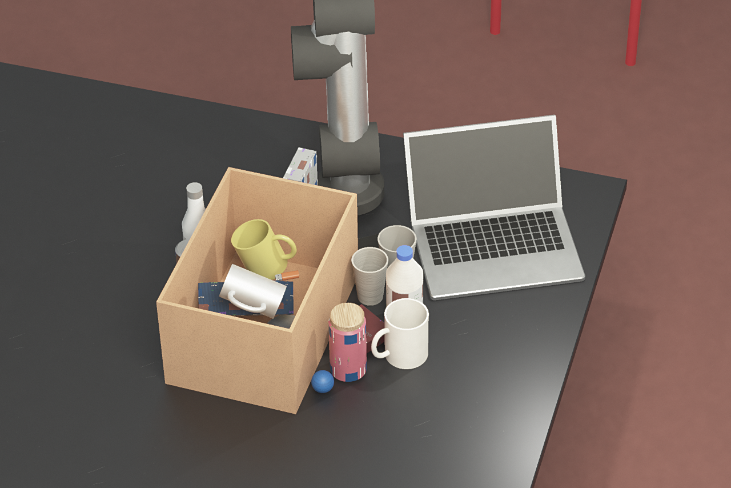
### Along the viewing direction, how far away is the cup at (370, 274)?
4.24 meters

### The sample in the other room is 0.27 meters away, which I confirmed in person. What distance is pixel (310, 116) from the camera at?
5.77 meters

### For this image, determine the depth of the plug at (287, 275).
4.2 meters

